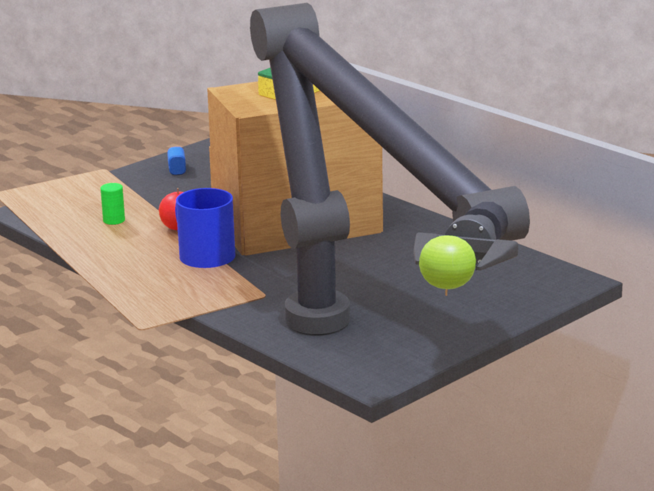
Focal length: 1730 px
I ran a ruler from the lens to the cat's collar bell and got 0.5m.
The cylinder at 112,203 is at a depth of 2.9m.
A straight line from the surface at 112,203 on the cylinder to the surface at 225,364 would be 1.6m long.
